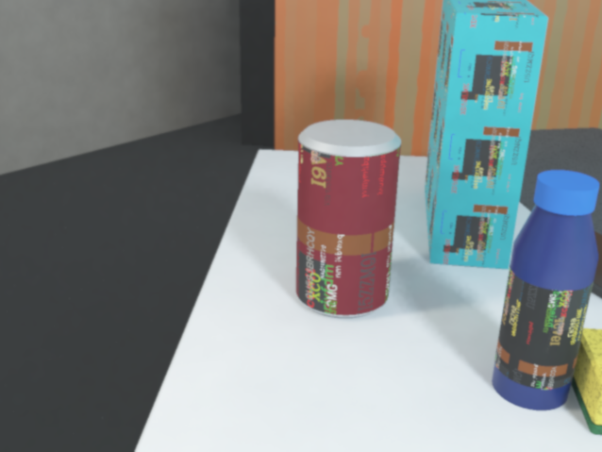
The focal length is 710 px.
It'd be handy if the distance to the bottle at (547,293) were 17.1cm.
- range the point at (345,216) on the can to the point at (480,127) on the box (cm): 13.4
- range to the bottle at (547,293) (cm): 37
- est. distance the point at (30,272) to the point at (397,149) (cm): 180.3
